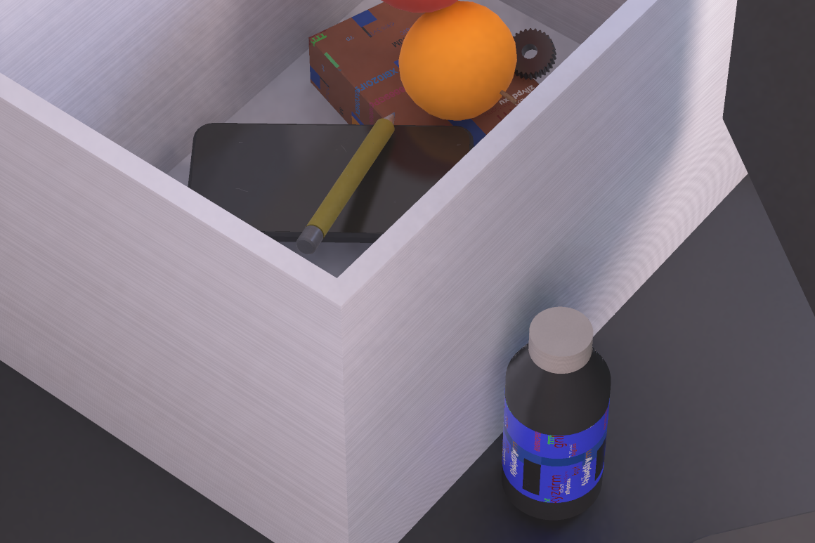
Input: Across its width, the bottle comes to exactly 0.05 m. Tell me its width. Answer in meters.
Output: No need to estimate: it's 0.05 m.
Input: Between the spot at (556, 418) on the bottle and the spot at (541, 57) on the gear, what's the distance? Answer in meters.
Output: Straight line: 0.27 m.
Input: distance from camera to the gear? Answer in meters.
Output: It's 1.5 m away.
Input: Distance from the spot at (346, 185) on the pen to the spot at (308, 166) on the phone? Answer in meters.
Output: It comes to 0.05 m.
